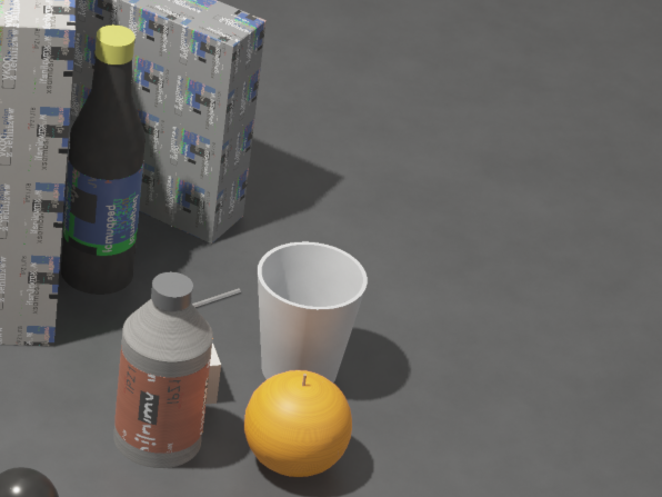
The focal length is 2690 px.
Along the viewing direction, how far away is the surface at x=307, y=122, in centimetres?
around 242 cm
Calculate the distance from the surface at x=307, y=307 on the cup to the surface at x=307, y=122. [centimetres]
around 41 cm
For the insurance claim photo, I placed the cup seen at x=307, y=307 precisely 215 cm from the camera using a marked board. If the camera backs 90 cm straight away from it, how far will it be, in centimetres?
305 cm
